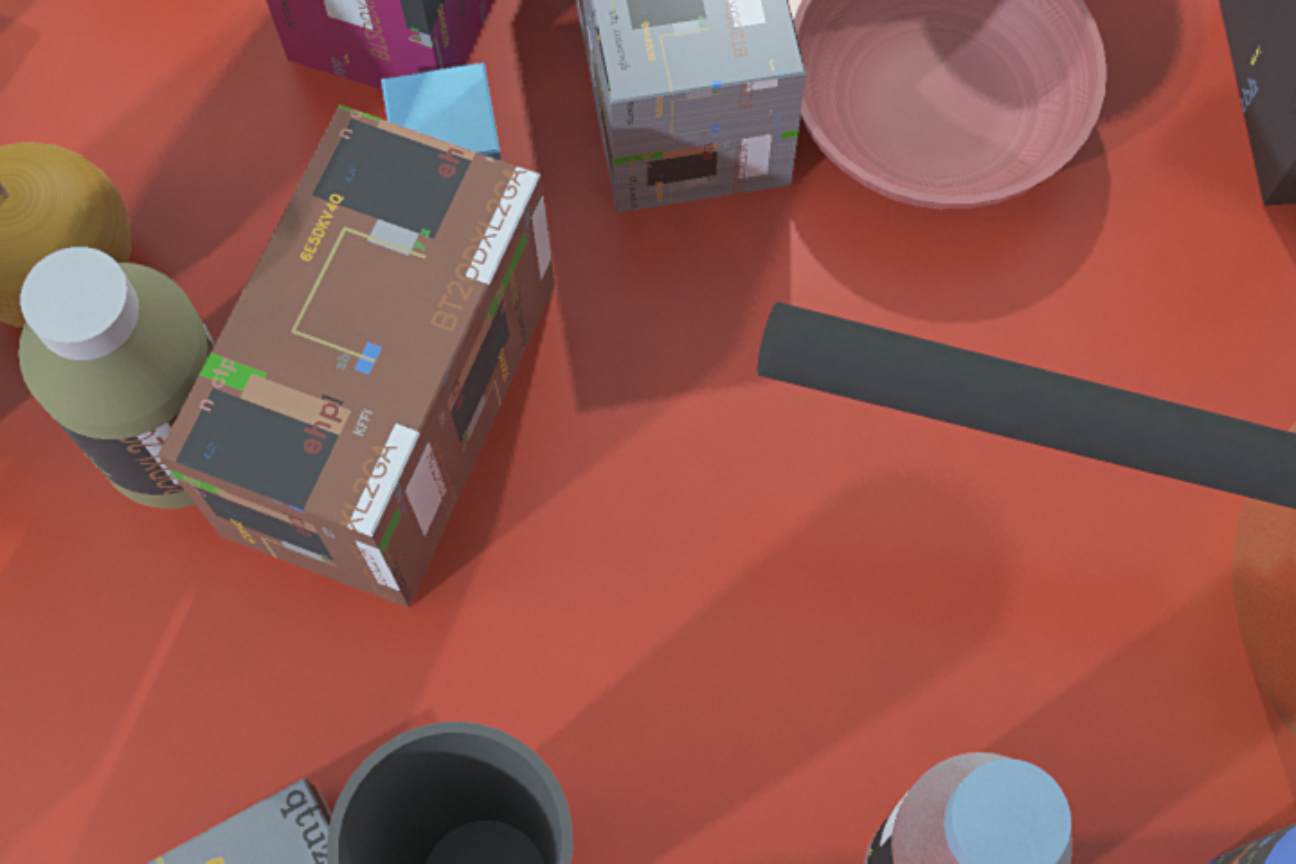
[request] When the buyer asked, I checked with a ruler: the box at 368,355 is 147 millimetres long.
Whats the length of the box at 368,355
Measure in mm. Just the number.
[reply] 147
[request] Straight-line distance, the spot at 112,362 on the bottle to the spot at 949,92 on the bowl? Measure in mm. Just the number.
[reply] 321
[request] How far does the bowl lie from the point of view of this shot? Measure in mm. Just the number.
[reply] 669
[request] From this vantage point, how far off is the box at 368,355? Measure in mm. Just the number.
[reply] 542
